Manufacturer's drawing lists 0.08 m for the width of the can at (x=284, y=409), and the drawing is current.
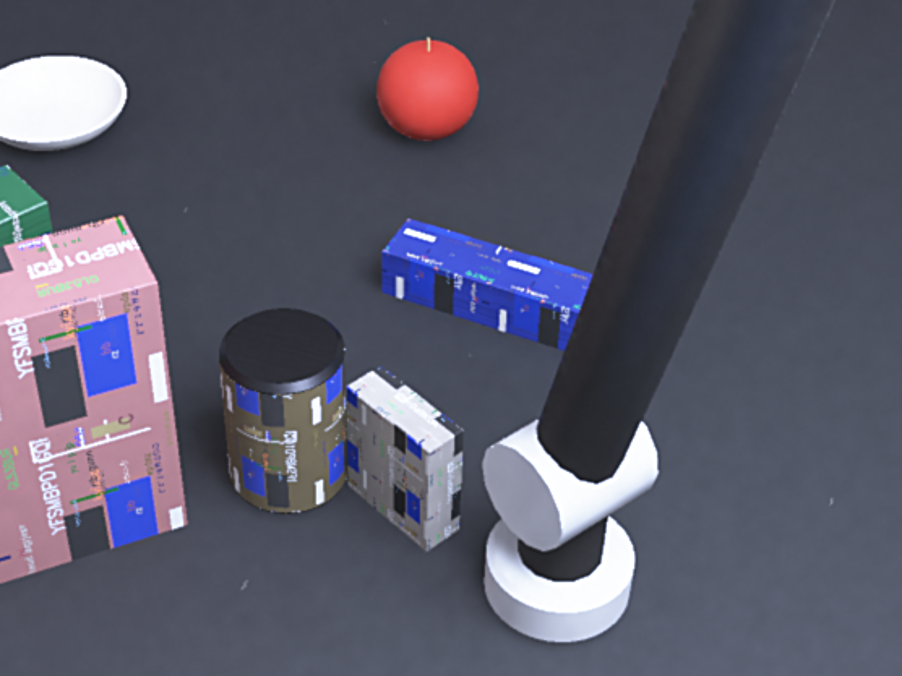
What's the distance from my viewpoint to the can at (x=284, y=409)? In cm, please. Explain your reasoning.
Actual size = 8.0 cm (given)
Opposite edges: (224, 412), (346, 409)
Size in pixels = √((346 − 224)² + (412 − 409)²) = 122 px
Focal length ≈ 1660 px
Depth = focal length × actual size ÷ size in pixels = 1660 × 8.0 ÷ 122 = 108.9 cm
